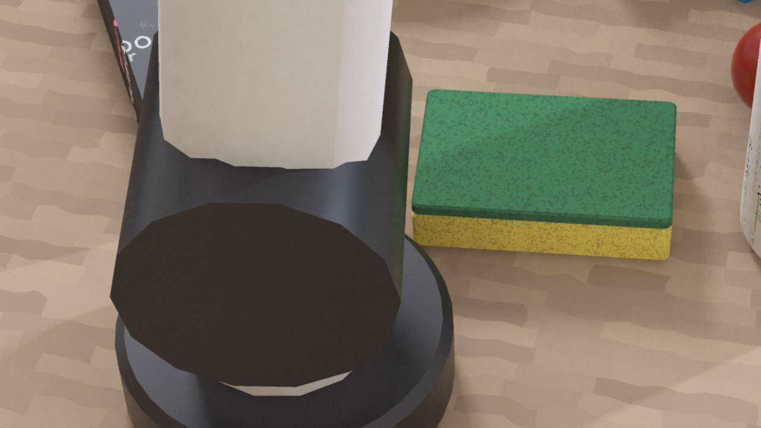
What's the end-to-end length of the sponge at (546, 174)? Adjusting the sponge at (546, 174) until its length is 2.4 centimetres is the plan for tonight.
Around 10.3 centimetres long.

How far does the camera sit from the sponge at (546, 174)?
Approximately 86.6 centimetres.

